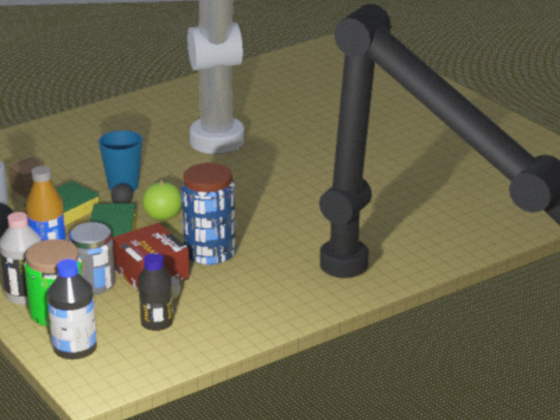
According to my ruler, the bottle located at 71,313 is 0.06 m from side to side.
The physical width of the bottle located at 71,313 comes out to 0.06 m.
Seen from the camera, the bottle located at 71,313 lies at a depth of 1.98 m.
